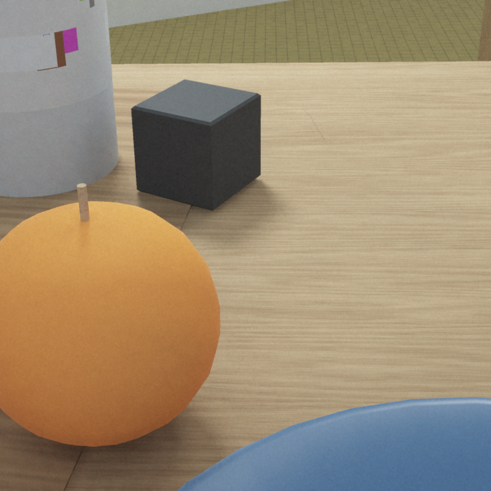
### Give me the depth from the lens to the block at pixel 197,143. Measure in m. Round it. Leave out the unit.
0.38

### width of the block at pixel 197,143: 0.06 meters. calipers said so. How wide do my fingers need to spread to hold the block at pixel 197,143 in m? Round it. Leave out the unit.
0.06

